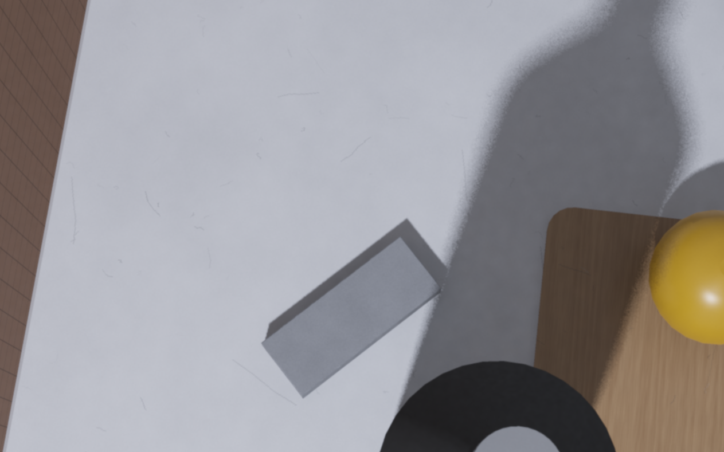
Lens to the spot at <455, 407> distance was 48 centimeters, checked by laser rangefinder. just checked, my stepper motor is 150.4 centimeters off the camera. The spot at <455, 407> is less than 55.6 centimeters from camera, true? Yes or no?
Yes.

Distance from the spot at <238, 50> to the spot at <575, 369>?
19.2 centimeters.

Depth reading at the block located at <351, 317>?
68.3 centimeters.

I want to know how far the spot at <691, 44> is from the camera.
71.7 centimeters.

